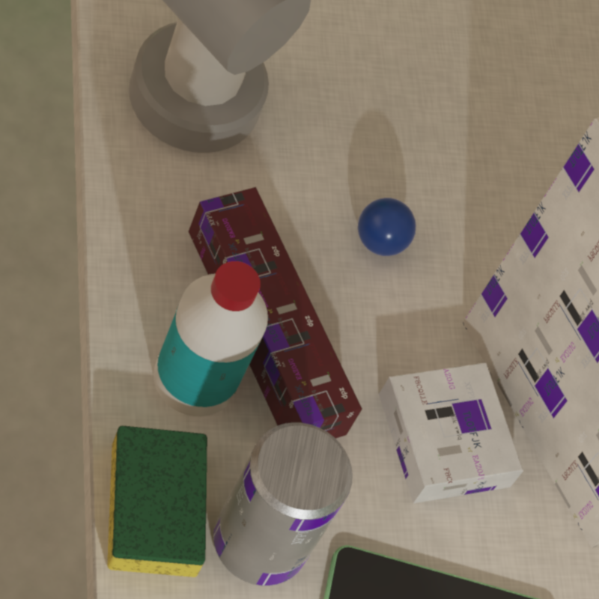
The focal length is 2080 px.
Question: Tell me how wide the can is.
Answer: 6 cm

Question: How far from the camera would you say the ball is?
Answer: 151 cm

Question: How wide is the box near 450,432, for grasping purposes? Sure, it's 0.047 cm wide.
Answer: About 8 cm, going by the photo. Is 0.047 cm a typo?

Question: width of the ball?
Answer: 4 cm

